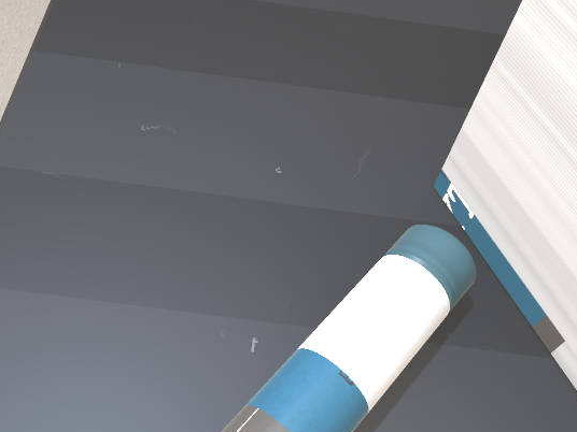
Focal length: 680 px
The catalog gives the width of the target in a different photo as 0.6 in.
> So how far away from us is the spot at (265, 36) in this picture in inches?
6.3 in.
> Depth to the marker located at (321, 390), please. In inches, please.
3.9 in.
